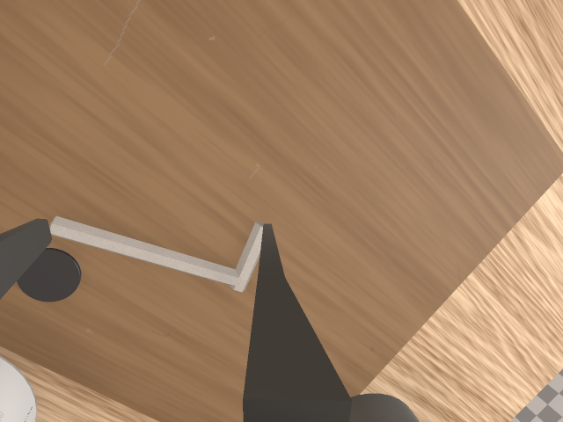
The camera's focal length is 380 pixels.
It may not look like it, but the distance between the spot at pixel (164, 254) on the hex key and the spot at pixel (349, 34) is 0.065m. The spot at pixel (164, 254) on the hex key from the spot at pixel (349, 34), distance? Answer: I'll go with the given 0.065m.
